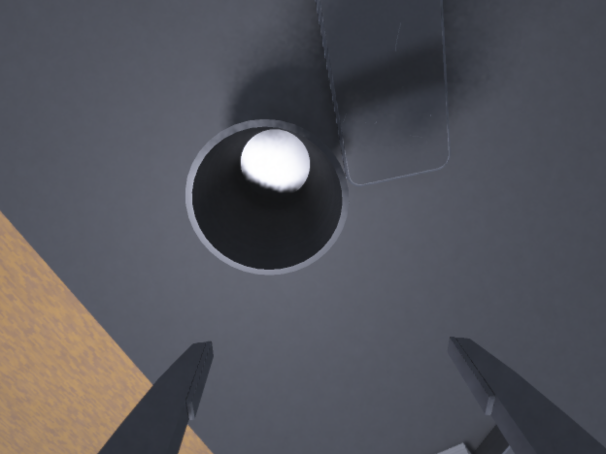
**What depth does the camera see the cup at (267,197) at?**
approx. 0.242 meters

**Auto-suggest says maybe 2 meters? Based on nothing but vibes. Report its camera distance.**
approx. 0.242 meters

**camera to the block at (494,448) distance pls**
approx. 0.331 meters

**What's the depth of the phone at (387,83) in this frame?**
approx. 0.214 meters

